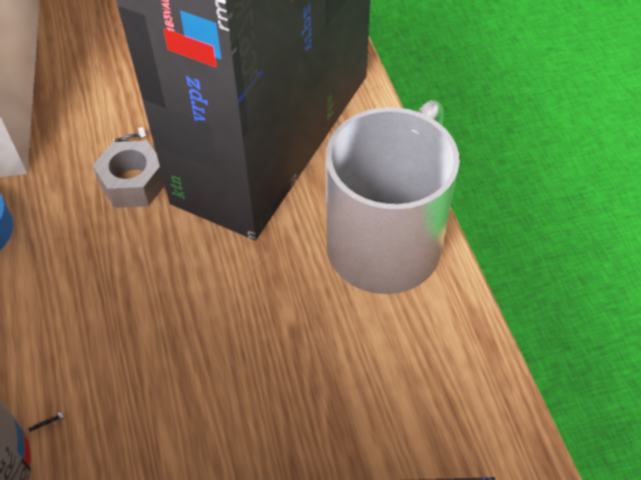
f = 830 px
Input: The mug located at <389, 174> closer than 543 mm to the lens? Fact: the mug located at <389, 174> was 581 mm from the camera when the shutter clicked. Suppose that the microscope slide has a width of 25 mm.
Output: No.
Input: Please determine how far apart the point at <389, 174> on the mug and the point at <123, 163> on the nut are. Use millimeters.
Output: 199 mm.
